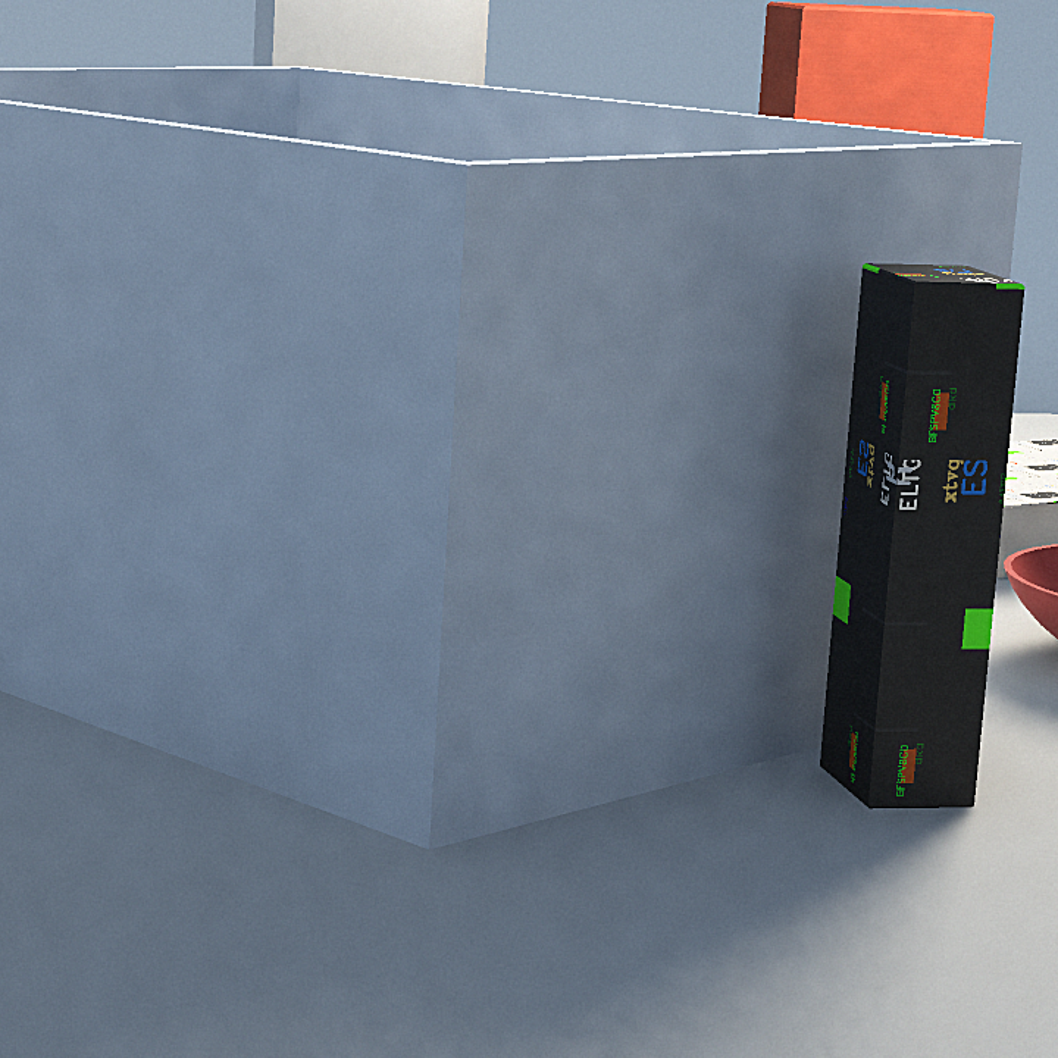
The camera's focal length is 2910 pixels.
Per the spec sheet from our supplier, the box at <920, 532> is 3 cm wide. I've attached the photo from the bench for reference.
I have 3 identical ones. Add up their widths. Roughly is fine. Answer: 9 cm
